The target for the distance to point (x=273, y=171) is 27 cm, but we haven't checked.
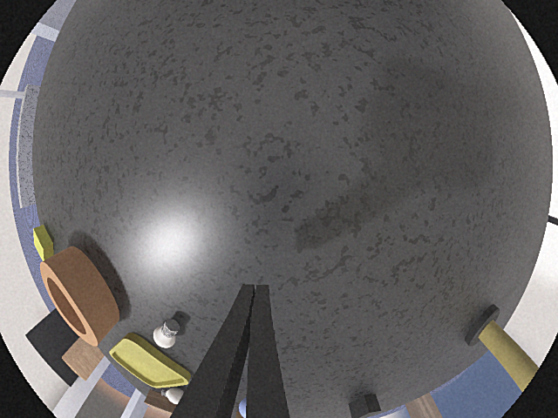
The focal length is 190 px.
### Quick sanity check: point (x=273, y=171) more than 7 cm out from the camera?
yes

